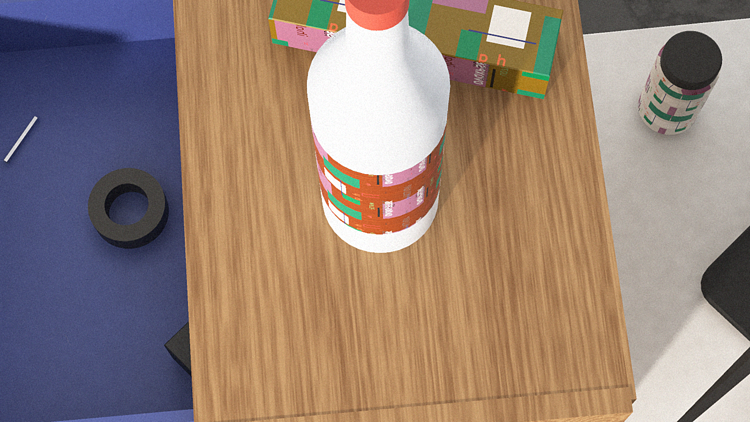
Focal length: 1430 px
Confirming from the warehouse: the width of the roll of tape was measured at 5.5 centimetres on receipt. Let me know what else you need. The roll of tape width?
It's 5.5 centimetres.
